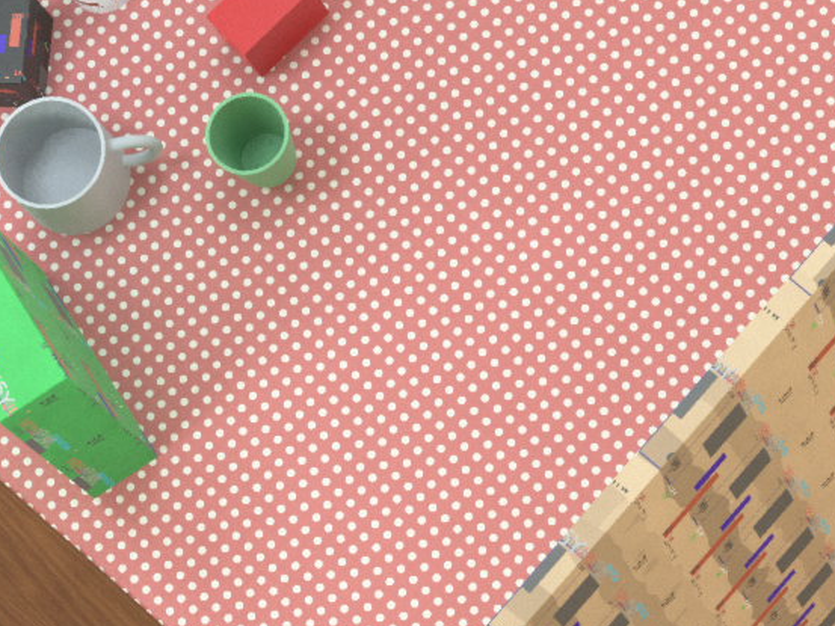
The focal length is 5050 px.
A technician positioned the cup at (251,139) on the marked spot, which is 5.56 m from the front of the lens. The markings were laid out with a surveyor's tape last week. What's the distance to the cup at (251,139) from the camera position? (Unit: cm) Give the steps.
Depth ~ 556.0 cm (from the question)
So the depth is 556.0 cm.
